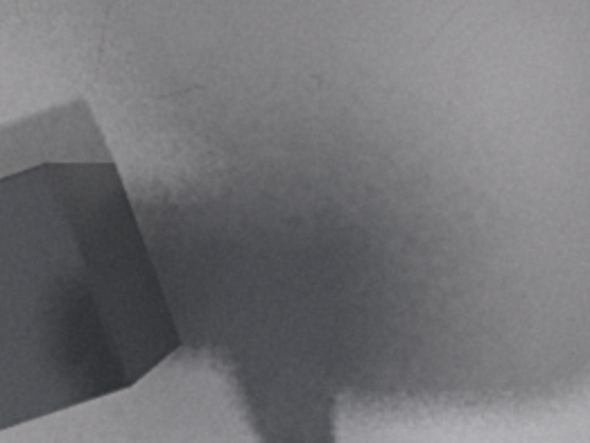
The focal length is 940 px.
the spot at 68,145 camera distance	0.15 metres
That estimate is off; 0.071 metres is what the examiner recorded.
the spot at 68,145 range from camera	0.071 metres
